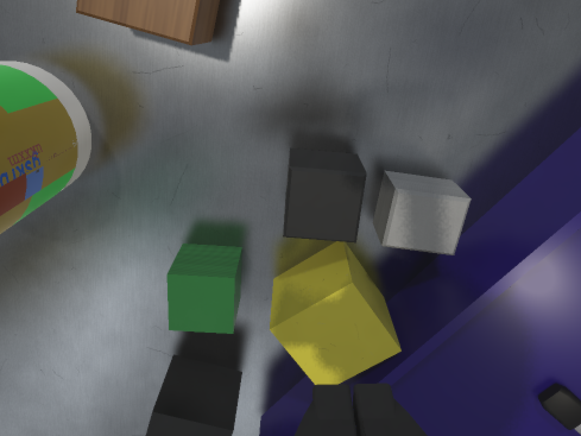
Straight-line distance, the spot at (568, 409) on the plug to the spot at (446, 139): 18 cm.
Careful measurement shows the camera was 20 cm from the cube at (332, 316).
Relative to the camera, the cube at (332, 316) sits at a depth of 20 cm.
